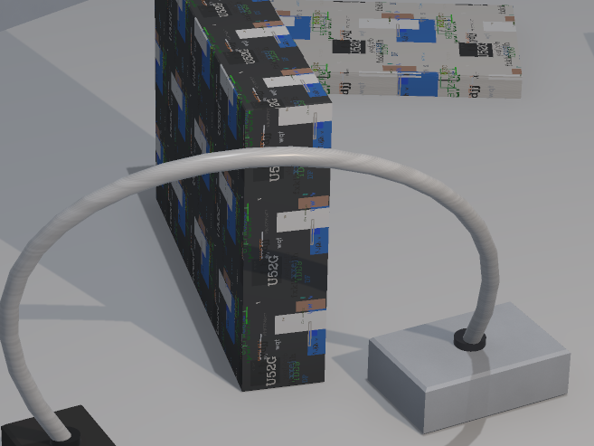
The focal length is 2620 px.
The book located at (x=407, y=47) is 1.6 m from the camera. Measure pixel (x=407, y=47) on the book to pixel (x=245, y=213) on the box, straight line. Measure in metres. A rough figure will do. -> 0.4 m
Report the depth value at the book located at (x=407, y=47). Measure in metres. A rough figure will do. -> 1.6 m
